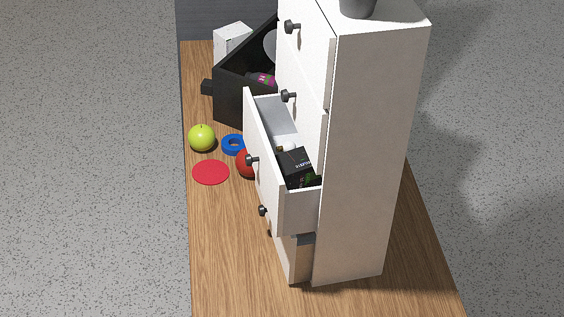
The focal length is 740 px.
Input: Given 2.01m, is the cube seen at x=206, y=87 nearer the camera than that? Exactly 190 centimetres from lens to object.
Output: Yes.
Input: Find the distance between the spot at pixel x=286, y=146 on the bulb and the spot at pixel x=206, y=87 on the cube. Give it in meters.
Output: 0.47m.
